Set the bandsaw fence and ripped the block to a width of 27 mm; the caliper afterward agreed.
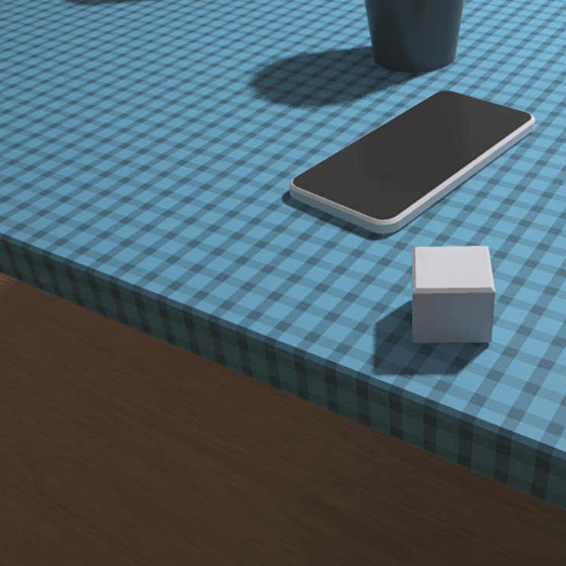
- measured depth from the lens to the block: 262 mm
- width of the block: 27 mm
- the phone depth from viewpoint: 365 mm
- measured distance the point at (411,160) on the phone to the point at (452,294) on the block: 120 mm
